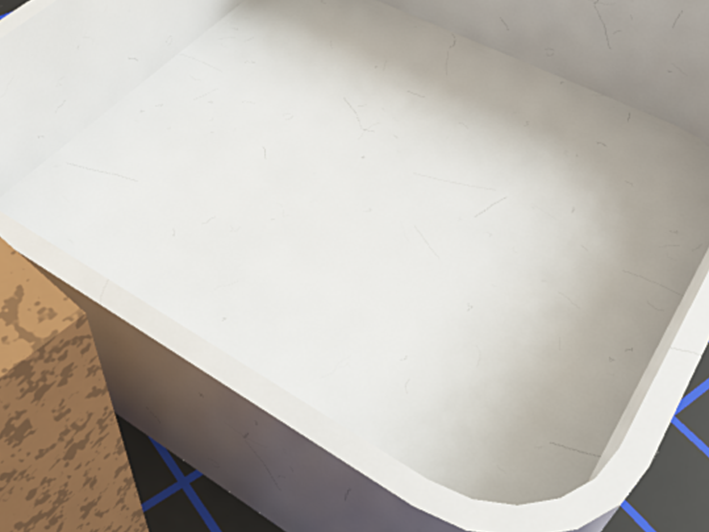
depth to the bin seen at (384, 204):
270 millimeters
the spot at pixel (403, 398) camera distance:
230 millimeters
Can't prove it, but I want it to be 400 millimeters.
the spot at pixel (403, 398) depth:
230 millimeters
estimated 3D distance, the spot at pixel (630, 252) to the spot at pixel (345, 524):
129 millimeters
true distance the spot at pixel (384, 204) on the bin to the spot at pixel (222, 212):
49 millimeters
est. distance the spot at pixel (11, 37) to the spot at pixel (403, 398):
143 millimeters
